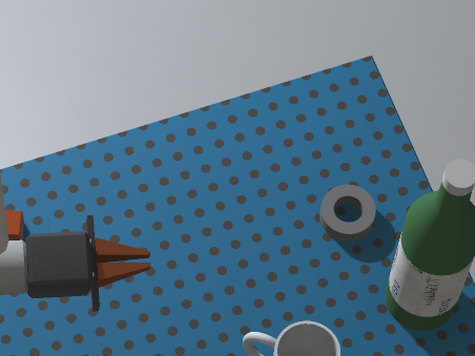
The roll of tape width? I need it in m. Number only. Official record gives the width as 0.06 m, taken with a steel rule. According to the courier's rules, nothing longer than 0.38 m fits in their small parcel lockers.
0.06
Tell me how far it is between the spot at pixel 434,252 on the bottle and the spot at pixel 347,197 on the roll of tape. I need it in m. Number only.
0.24
